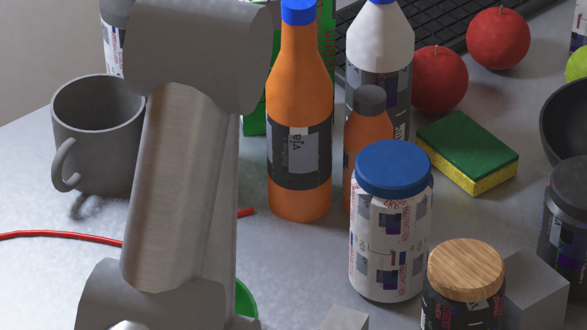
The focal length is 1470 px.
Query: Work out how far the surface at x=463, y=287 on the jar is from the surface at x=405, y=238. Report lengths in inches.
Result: It's about 4.5 in.
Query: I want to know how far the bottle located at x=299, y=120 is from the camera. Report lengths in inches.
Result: Around 50.7 in.
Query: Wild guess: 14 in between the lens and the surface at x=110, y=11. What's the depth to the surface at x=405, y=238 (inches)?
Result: That's 48.6 in.
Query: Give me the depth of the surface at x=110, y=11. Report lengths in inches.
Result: 56.6 in or so.
